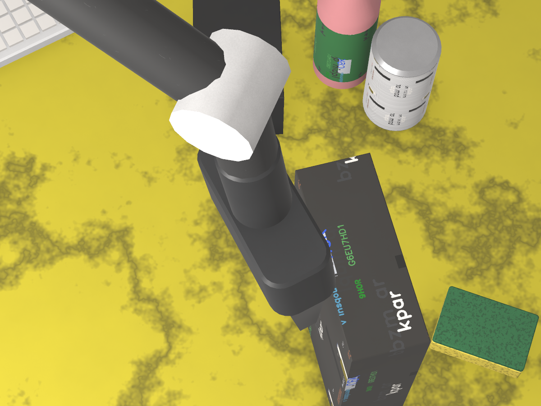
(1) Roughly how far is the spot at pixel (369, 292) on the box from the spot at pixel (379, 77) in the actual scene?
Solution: About 11.3 inches apart.
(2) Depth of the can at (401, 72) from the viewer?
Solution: Close to 45.2 inches.
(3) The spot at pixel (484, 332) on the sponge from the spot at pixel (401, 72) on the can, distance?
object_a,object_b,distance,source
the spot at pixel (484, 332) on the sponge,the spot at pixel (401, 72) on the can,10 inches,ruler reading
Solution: It comes to 10 inches.
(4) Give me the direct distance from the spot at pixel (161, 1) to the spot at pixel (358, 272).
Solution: 19 inches
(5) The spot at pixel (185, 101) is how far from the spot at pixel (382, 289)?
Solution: I get 12.4 inches.
